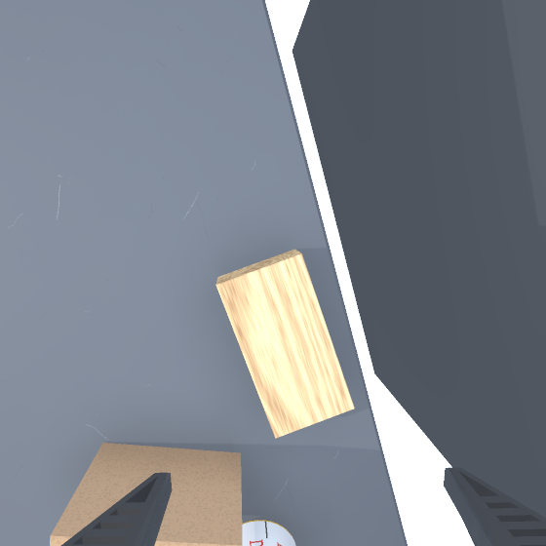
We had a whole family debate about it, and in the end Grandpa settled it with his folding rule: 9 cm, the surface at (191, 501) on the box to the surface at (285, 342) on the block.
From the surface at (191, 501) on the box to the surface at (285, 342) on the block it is 9 cm.
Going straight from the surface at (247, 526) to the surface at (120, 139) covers 23 cm.
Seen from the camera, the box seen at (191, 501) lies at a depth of 20 cm.
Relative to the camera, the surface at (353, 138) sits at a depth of 78 cm.
